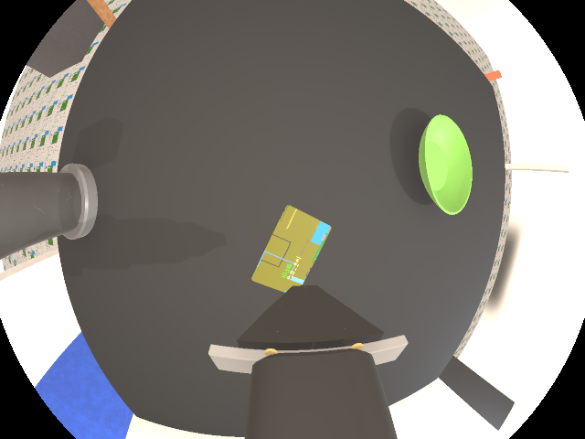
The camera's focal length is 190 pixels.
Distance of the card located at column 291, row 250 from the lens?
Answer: 0.192 metres
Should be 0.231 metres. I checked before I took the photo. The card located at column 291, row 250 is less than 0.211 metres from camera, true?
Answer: no
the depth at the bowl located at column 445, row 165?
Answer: 0.272 metres
